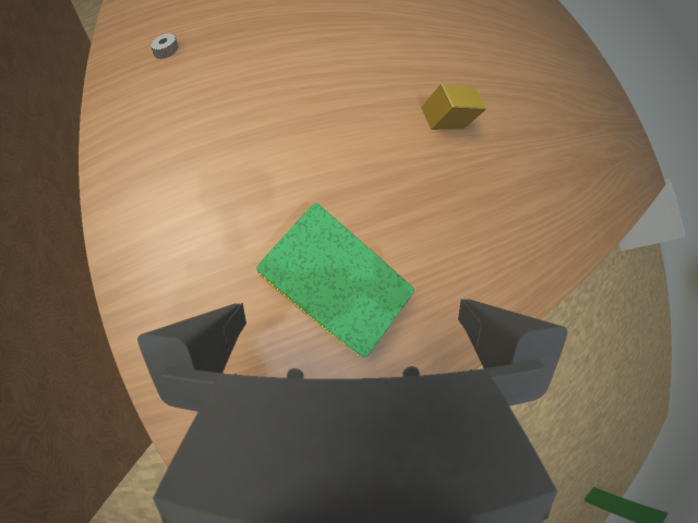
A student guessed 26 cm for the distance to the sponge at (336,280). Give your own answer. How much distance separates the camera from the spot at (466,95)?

24.4 cm.

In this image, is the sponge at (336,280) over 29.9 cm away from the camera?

No.

